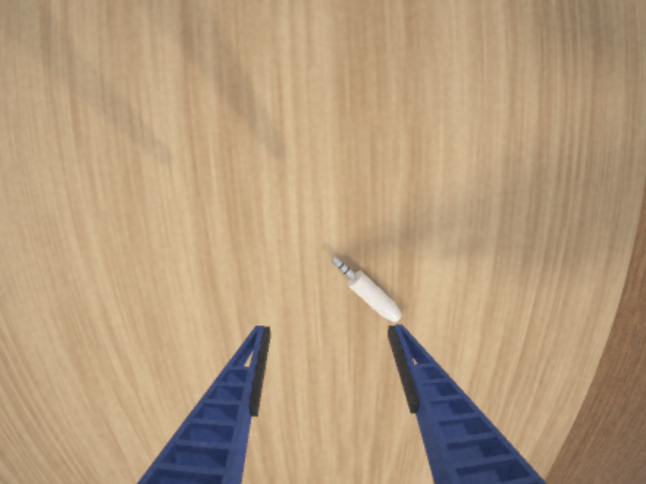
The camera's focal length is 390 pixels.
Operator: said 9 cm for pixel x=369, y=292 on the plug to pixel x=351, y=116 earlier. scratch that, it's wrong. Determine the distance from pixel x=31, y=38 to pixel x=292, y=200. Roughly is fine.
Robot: Between pixel x=31, y=38 and pixel x=292, y=200, the distance is 15 cm.
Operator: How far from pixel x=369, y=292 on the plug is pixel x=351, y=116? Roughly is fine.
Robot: A string stretched from pixel x=369, y=292 on the plug to pixel x=351, y=116 would measure 8 cm.
